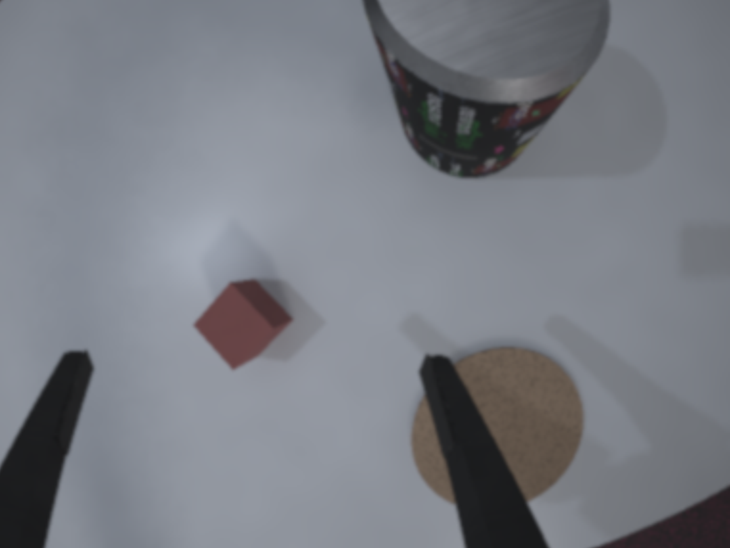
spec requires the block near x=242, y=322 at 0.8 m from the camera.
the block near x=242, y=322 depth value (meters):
0.202
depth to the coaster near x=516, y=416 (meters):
0.211
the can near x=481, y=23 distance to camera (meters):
0.092
